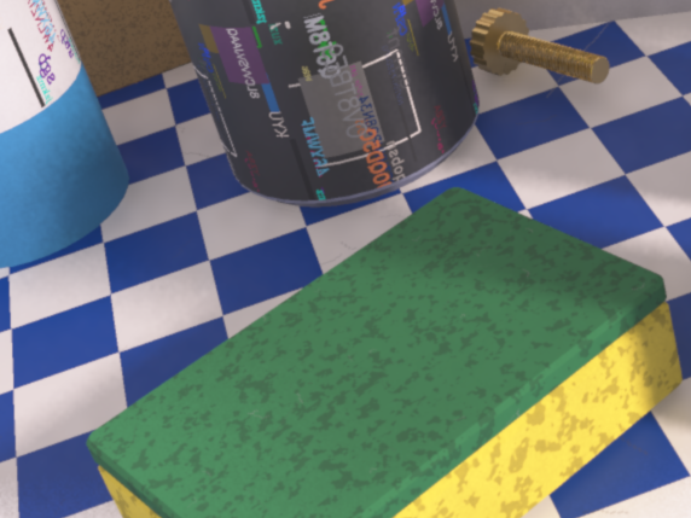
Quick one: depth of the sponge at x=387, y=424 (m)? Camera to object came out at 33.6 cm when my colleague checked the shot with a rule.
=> 0.336 m
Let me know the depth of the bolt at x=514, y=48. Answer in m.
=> approximately 0.504 m
